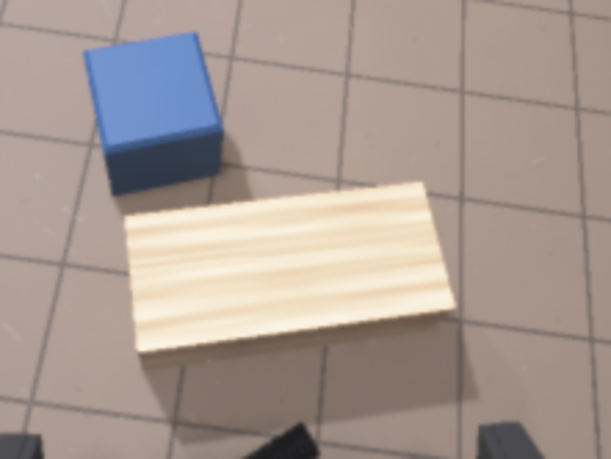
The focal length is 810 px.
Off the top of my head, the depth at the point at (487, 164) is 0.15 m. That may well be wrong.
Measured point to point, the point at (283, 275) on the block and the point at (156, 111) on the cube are 0.05 m apart.
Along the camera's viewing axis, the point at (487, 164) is 0.25 m out.
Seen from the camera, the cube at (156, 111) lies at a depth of 0.21 m.
